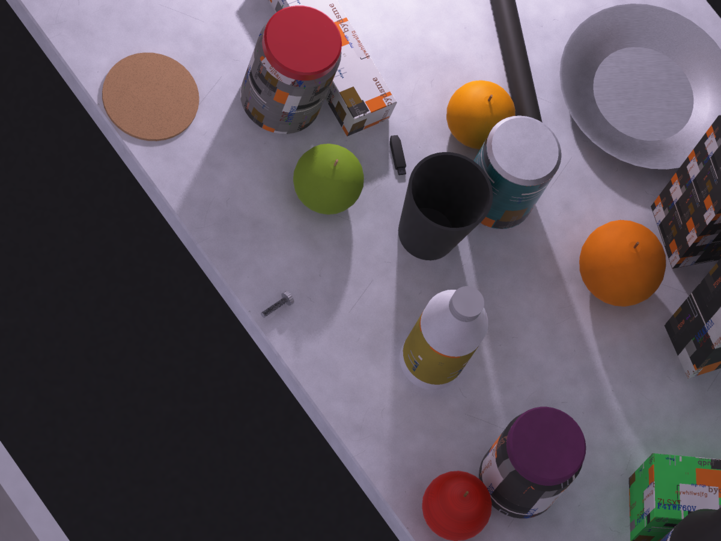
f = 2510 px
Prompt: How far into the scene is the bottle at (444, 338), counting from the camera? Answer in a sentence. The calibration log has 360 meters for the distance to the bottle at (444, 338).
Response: 360 meters can't be right. It looks like about 2.3 meters.

